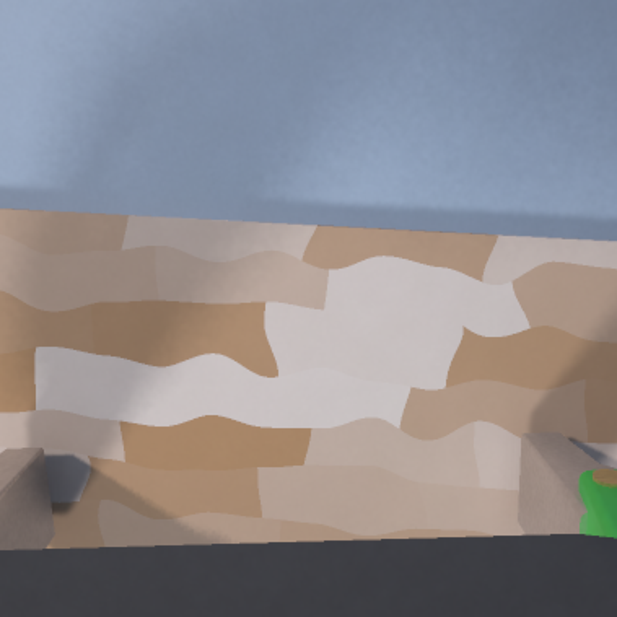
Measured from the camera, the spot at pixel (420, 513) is 12cm away.
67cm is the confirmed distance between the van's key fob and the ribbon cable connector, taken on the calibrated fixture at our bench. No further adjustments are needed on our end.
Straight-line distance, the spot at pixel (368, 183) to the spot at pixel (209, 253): 2.9cm.
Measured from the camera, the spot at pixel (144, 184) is 11.3cm away.
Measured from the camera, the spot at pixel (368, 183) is 11.3cm away.
